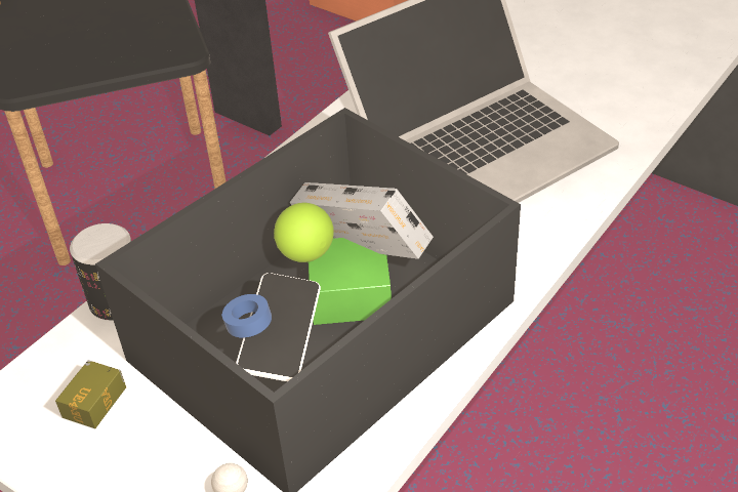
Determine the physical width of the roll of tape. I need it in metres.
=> 0.05 m
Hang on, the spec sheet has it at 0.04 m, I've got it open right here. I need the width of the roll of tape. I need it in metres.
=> 0.04 m
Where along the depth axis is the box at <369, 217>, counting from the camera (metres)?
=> 0.94 m
